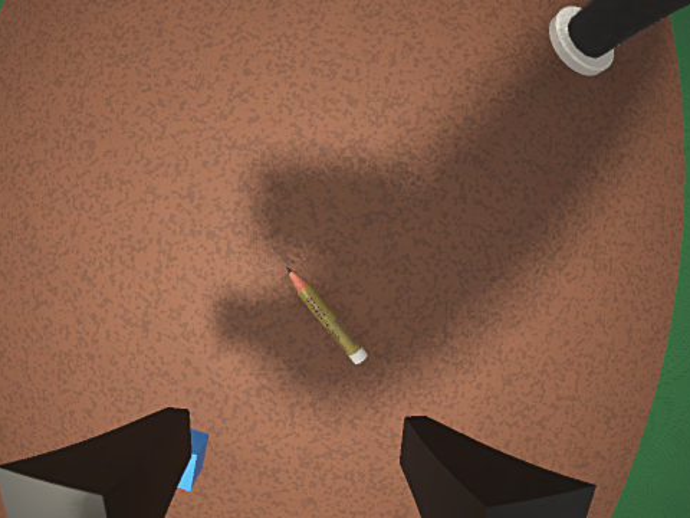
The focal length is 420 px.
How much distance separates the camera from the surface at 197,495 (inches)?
15.7 inches.
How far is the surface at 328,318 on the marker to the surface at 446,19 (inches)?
13.8 inches.
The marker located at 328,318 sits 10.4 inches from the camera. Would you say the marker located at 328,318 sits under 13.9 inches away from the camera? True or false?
True.
